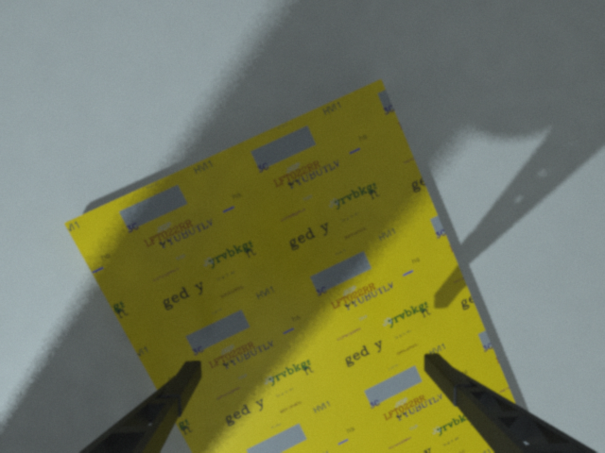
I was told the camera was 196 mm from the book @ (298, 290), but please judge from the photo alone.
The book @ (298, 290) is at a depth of 157 mm.
